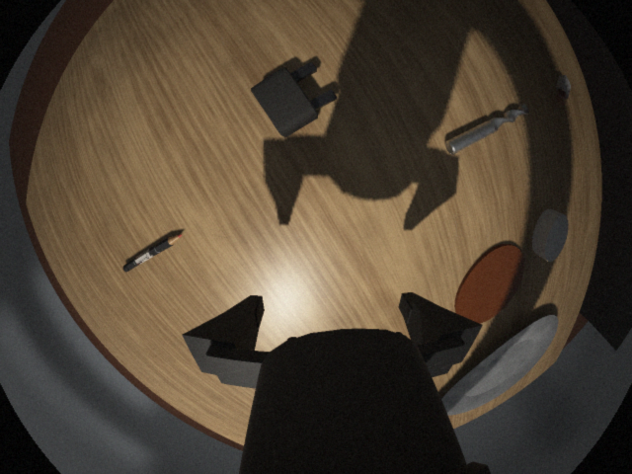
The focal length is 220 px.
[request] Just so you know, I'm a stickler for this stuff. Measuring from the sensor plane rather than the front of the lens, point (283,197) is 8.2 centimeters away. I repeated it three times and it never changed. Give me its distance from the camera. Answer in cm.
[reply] 8.2 centimeters.
